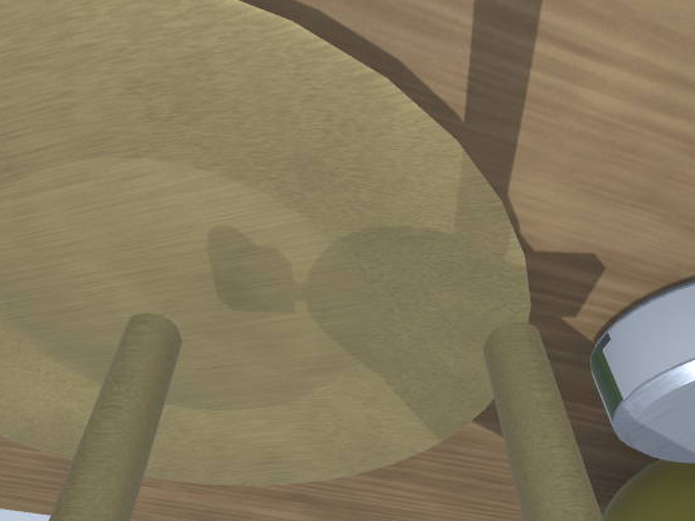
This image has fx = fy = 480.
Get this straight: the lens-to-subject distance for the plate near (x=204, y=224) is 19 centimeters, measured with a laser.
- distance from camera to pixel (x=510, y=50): 14.7 centimeters
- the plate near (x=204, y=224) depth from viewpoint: 19 centimeters
